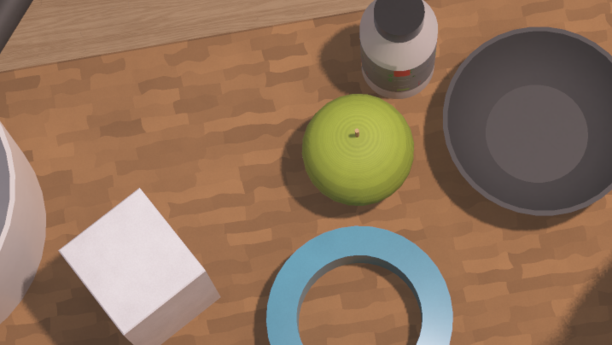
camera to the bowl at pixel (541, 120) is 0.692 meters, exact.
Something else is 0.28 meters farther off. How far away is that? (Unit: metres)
0.972 meters.

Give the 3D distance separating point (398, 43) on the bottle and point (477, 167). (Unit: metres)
0.072 meters.

